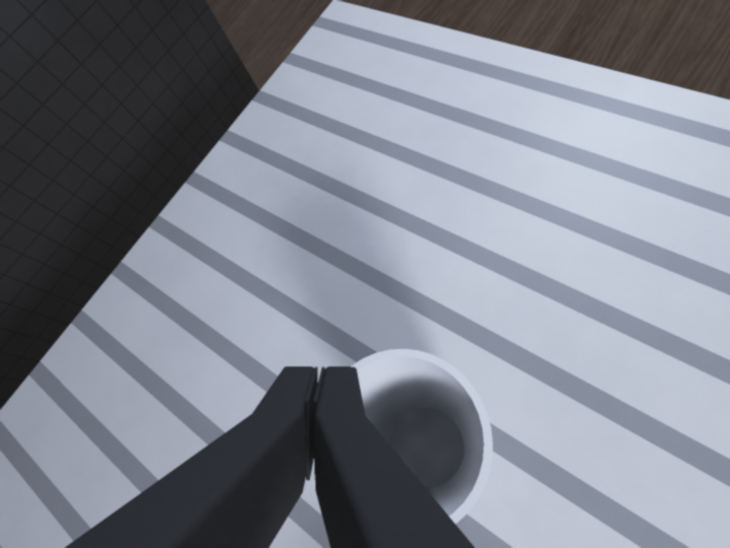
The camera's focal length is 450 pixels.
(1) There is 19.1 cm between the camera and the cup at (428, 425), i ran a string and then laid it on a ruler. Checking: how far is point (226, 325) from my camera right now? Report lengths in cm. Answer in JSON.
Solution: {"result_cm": 23.7}
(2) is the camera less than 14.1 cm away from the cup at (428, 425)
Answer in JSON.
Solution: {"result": false}
